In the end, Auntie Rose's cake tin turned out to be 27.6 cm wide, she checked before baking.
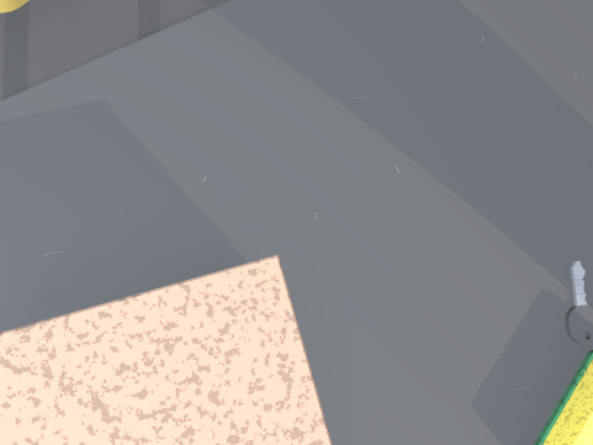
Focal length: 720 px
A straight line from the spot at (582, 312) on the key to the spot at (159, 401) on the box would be 22.5 cm long.
